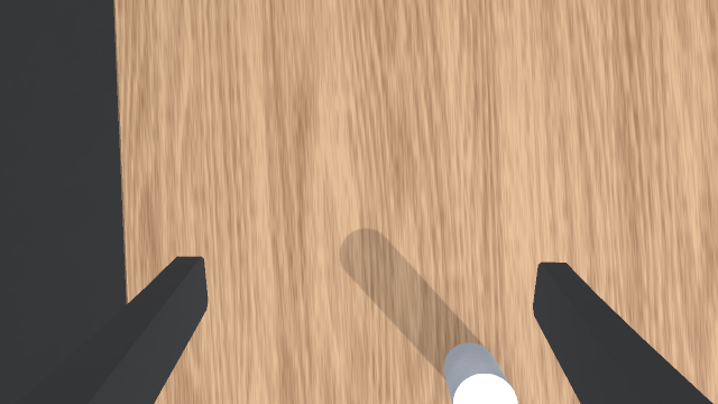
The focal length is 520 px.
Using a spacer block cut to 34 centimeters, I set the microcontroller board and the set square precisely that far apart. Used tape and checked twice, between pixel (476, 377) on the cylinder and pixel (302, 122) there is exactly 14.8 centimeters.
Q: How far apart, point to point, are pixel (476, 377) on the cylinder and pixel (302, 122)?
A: 14.8 centimeters
